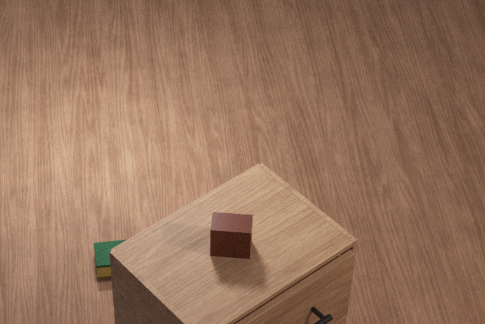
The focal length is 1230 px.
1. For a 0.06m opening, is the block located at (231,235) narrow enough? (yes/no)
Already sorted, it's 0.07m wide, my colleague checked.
No.
